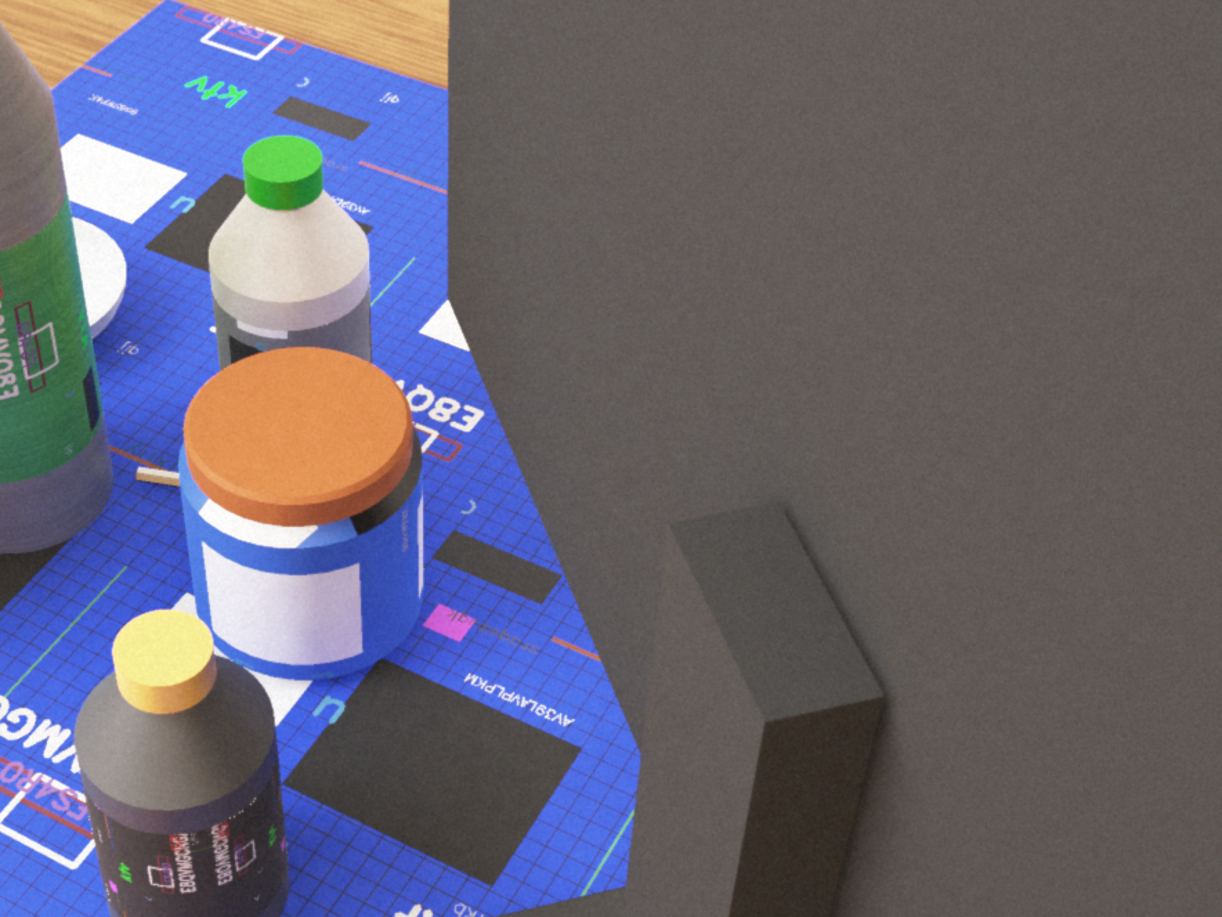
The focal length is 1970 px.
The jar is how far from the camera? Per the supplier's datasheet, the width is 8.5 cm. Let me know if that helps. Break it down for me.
Actual size ≈ 8.5 cm (your figure)
Edges: (184, 513), (422, 513)
Apparent size = 422 - 184 = 238 px
Distance from the camera = focal length * actual size / apparent size = 1970 * 8.5 / 238 = 70.4 cm
